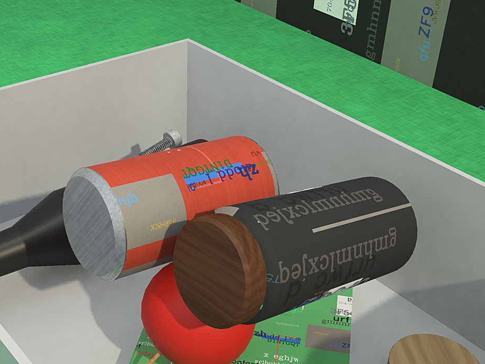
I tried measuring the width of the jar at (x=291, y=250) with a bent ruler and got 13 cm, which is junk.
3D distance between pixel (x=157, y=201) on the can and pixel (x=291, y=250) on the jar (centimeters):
8
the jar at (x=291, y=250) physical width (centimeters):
6.1
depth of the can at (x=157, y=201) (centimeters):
39.5
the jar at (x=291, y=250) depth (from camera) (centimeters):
36.6
